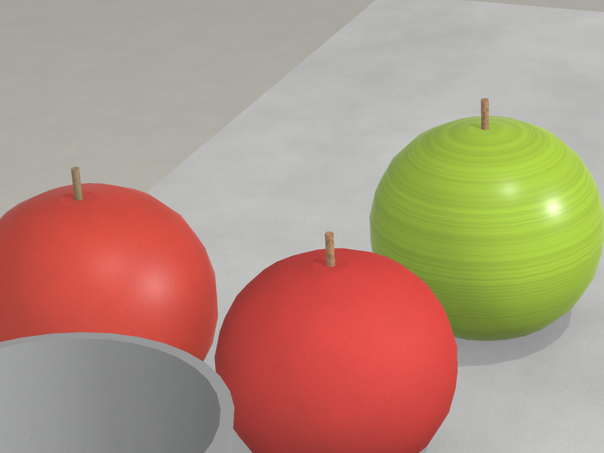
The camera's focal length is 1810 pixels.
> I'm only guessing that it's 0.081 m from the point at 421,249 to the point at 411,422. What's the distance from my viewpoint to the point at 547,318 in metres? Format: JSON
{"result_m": 0.588}
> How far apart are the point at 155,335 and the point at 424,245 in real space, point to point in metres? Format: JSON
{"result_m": 0.094}
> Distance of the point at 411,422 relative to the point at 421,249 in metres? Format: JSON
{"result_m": 0.082}
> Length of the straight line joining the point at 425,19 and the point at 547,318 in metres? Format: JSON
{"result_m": 0.348}
